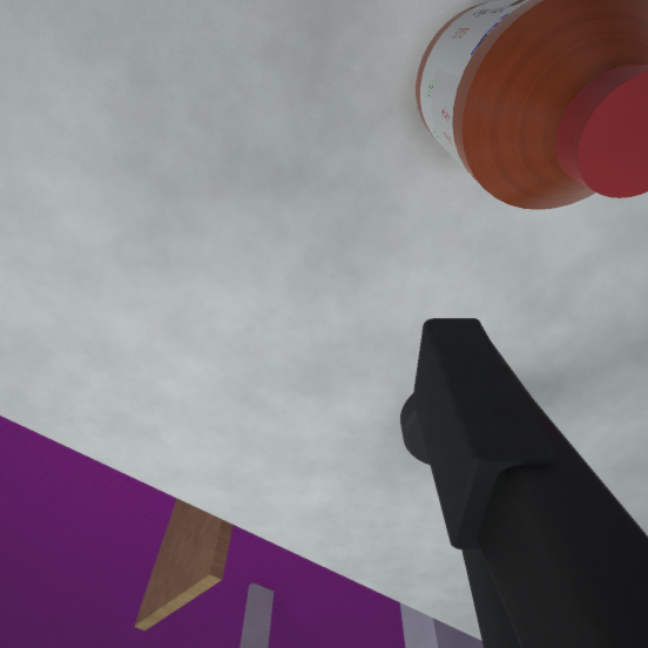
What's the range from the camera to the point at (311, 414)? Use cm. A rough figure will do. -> around 36cm
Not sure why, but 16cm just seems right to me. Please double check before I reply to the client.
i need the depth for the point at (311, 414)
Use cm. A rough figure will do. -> around 36cm
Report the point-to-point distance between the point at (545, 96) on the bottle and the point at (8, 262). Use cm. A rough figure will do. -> around 32cm
